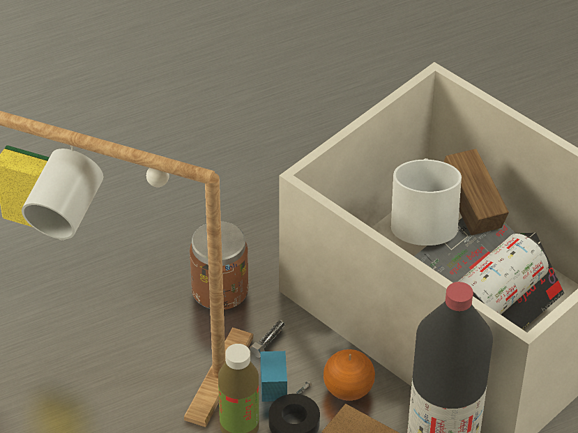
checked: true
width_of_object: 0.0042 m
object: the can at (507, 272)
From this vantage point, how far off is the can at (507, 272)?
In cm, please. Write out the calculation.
0.0042 m can't be right, so I'll go by the picture.
Real size ≈ 6.5 cm
Edge pixels: (490, 253), (525, 292)
Size in the image = √((525 - 490)² + (292 - 253)²) = 52 px
Focal length ≈ 1780 px
Distance = focal length × real size / size in the image = 1780 × 6.5 / 52 = 222.5 cm
